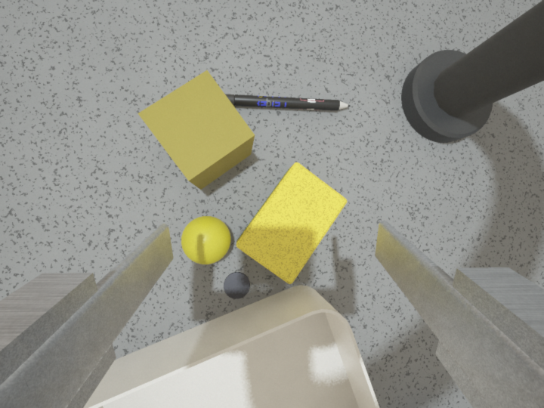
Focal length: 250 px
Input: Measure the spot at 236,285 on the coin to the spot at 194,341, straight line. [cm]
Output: 5.5cm.
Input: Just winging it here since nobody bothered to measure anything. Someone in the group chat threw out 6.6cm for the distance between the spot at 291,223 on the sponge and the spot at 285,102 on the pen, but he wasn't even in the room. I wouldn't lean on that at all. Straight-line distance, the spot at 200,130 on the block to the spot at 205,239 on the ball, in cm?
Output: 8cm.
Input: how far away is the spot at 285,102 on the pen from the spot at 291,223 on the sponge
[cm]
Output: 11.4cm.
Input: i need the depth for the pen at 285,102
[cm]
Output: 23.5cm.
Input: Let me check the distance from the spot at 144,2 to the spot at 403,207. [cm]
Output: 31.5cm.
